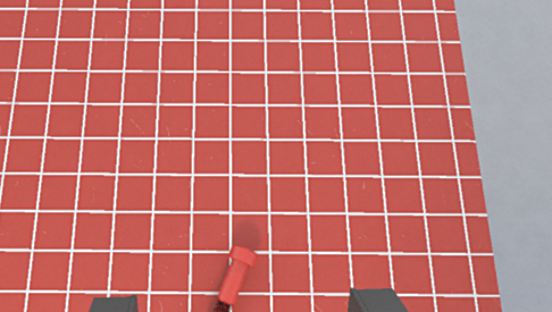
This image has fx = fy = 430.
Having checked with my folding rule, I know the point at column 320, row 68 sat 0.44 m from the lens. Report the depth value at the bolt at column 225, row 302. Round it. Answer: 0.34 m
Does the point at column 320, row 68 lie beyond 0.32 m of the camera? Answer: yes
